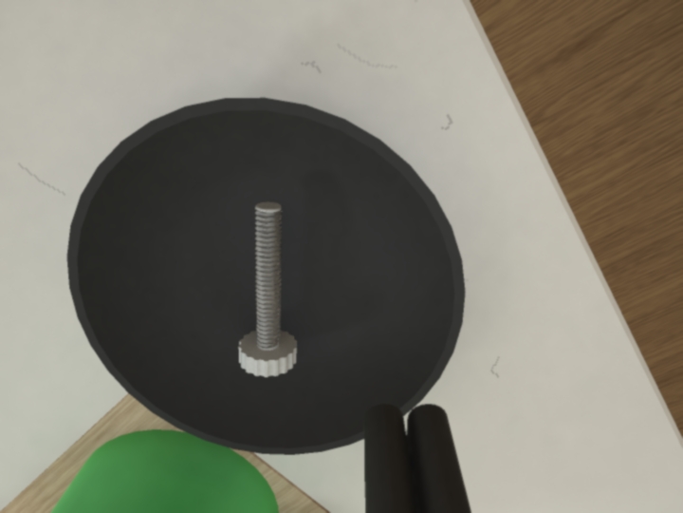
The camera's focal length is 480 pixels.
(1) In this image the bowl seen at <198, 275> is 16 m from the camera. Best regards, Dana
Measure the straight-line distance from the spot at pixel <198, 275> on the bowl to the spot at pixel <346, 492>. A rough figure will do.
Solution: Around 11cm, point to point.
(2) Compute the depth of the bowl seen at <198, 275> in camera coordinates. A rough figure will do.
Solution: Roughly 16cm. The 16 m figure must have the wrong number or unit.
